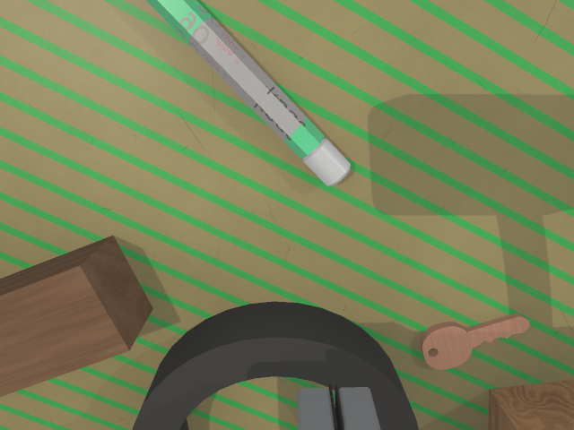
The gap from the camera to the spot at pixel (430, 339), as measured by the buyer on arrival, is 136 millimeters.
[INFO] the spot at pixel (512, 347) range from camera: 141 millimeters
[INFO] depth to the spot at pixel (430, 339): 136 millimeters
